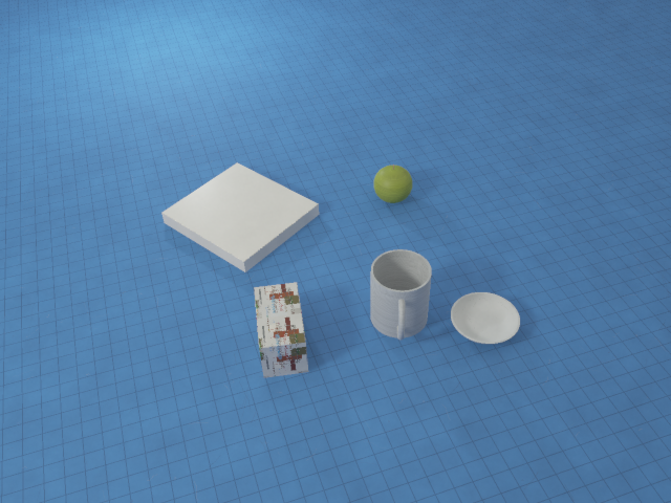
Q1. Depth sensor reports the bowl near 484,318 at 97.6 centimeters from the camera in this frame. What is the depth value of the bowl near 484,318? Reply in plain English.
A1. Depth: 97.6 centimeters.

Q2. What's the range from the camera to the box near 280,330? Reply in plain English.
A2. That's 89.2 centimeters.

